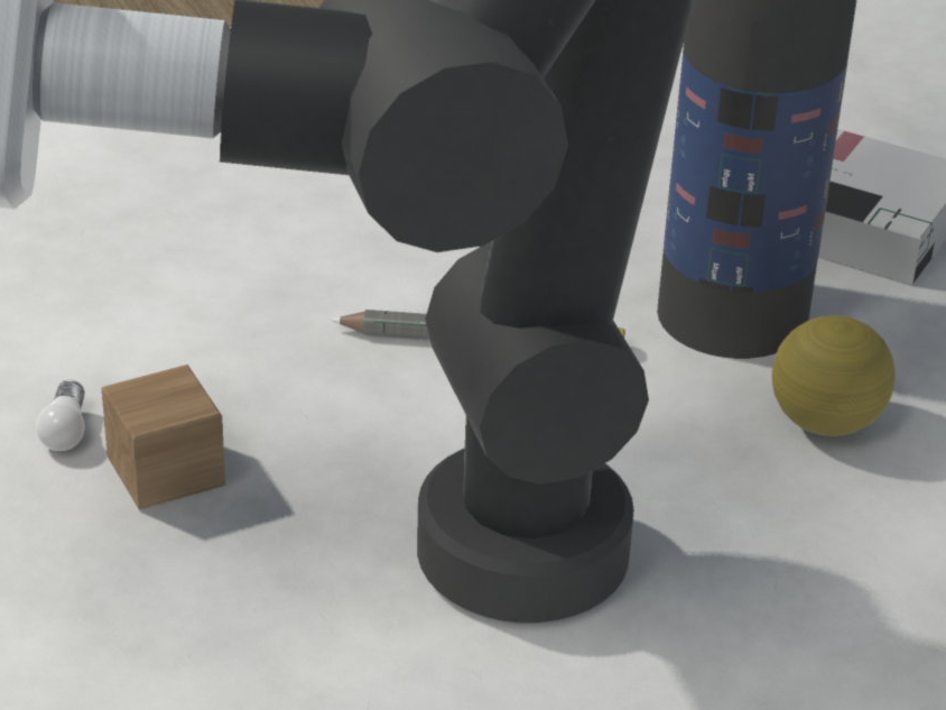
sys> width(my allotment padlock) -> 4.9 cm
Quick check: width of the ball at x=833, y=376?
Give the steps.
Depth ≈ 110.5 cm
Opposite edges: (790, 418), (876, 332)
Size in the image = √((876 − 790)² + (418 − 332)²) = 122 px
Focal length ≈ 2380 px
Physical size = depth × size in the image / focal length = 110.5 × 122 / 2380 = 5.7 cm
